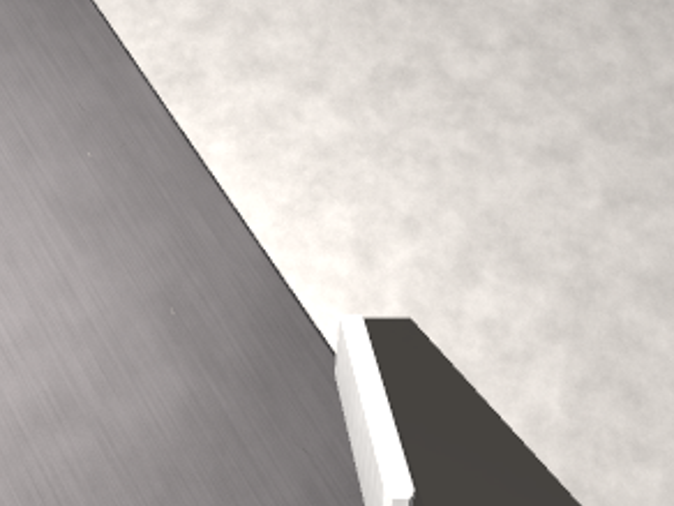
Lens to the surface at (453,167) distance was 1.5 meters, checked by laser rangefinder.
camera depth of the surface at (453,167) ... 1.5 meters
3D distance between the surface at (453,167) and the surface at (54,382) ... 1.21 meters
